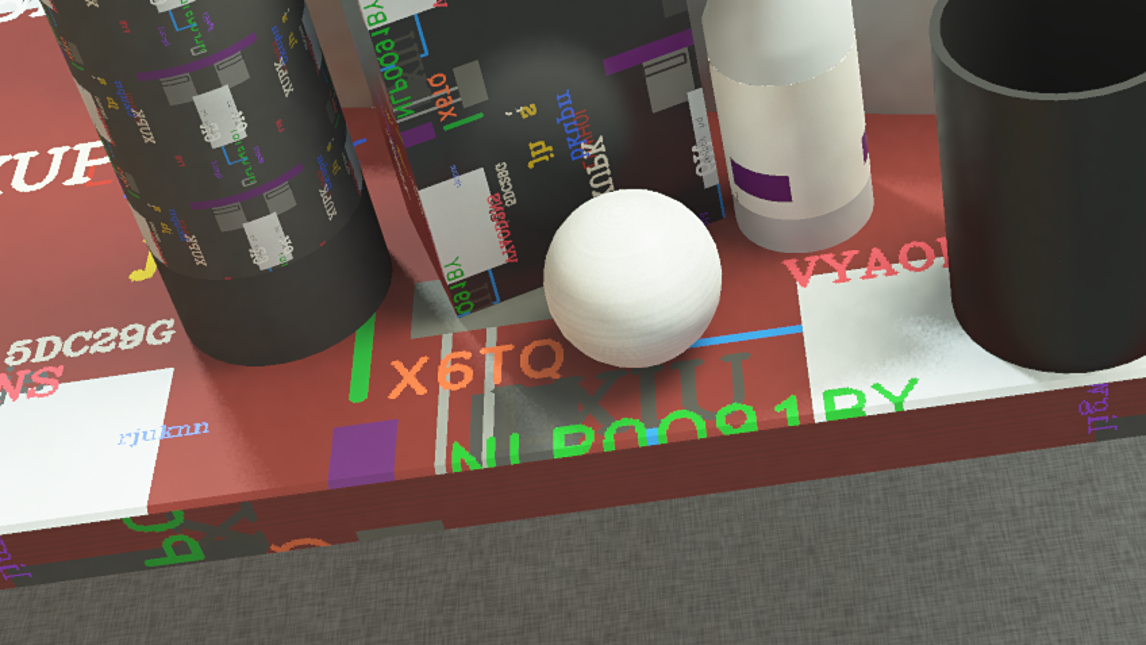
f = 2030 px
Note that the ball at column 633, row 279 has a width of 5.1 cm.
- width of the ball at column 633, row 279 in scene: 5.1 cm
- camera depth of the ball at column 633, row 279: 57 cm
